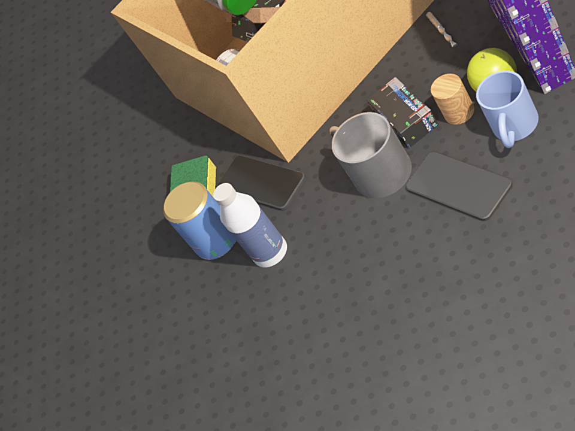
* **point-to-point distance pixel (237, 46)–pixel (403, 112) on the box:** 0.4 metres
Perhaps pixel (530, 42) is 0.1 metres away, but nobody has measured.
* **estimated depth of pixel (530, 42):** 1.9 metres
